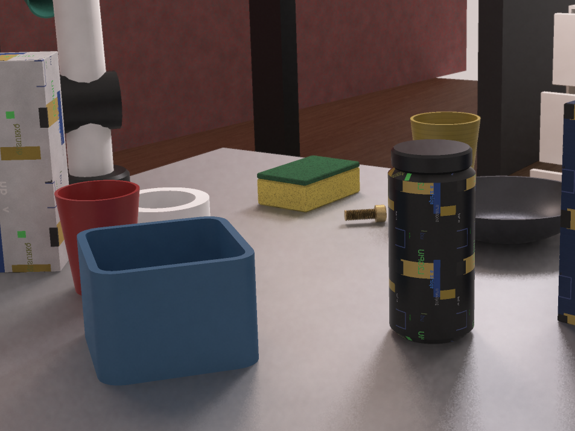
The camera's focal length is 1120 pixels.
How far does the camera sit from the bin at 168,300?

about 0.812 meters

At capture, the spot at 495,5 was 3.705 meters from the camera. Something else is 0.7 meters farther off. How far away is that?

4.405 meters

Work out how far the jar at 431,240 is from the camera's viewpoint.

about 0.847 meters

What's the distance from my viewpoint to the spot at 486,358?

about 0.845 meters

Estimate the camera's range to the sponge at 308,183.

about 1.246 meters

